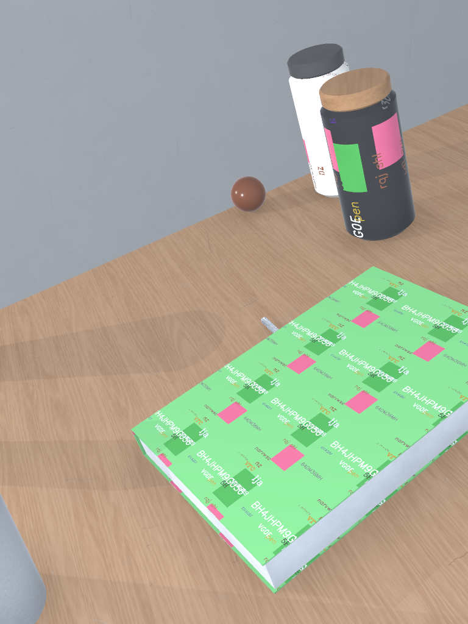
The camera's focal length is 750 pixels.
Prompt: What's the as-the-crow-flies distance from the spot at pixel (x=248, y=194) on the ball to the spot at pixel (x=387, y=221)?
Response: 7 in.

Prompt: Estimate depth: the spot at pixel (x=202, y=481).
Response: 19.4 in.

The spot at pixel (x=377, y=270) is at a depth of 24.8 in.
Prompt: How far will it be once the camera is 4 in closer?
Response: 20.8 in.

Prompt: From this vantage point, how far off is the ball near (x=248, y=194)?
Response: 32.1 in.

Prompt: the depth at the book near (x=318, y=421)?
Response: 19.9 in.

